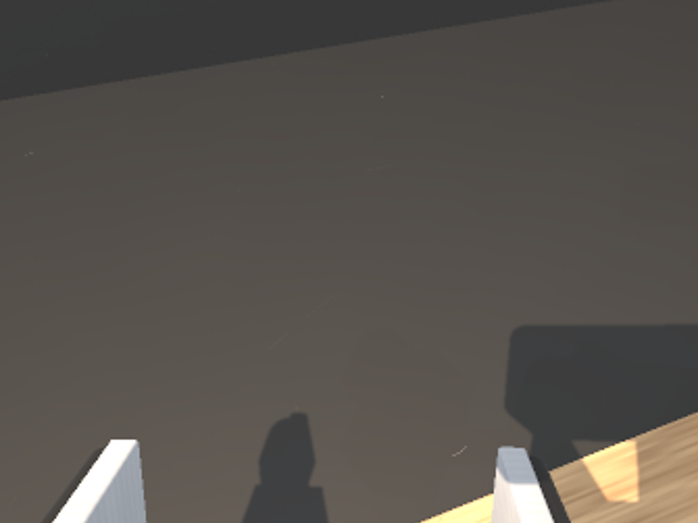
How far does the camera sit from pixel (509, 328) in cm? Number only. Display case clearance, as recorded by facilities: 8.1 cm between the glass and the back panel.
22.9
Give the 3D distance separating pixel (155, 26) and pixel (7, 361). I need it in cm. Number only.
241.6
